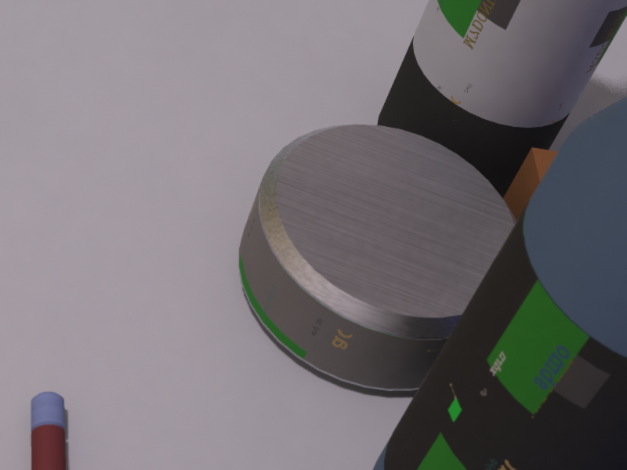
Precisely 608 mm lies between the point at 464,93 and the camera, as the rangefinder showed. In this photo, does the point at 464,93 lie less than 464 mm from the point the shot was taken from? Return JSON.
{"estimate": false}
